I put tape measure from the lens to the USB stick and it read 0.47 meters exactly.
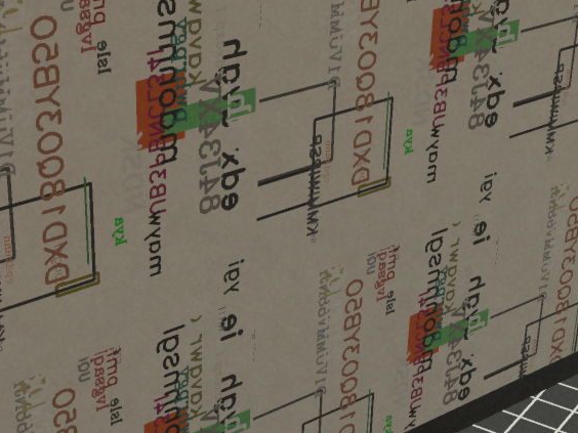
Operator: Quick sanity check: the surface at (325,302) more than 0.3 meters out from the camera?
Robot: yes
